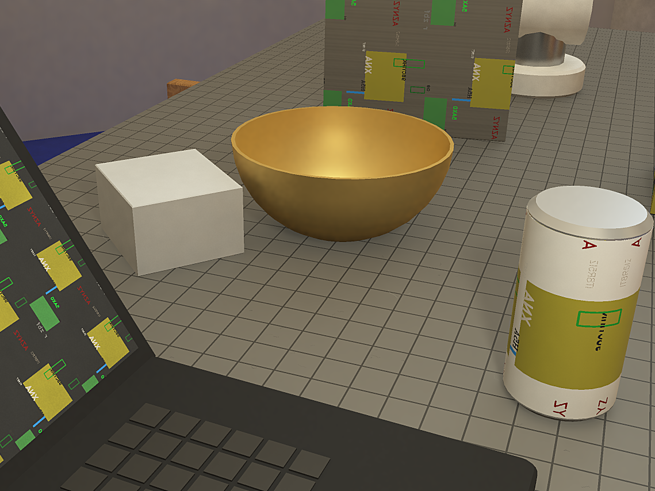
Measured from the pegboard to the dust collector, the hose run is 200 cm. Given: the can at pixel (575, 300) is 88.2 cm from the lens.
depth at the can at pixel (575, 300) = 88.2 cm
